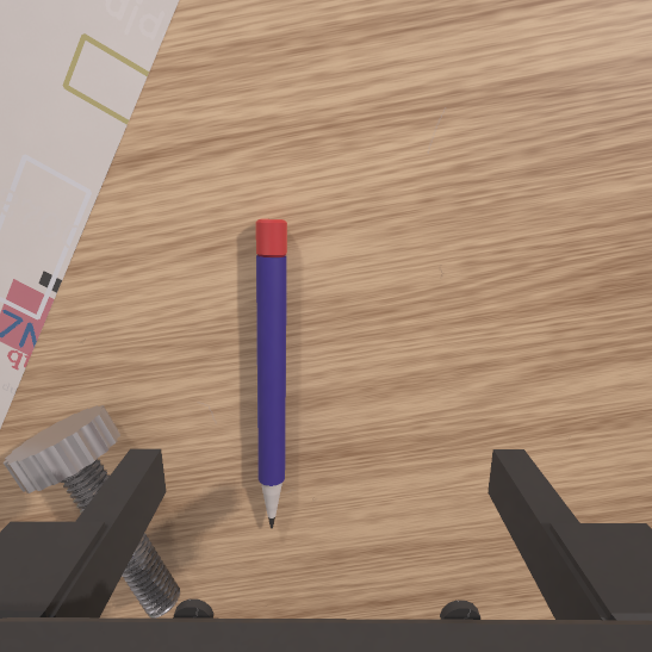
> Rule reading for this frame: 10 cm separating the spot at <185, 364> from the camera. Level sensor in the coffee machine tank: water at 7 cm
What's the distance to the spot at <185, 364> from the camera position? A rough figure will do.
10 cm
